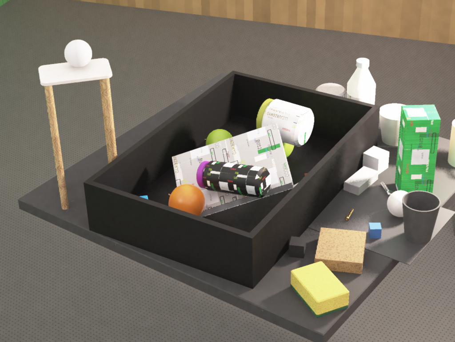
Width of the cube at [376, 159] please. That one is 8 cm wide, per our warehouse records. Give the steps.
True size = 8.0 cm (given)
No estimate is needed, so the answer is 8.0 cm.
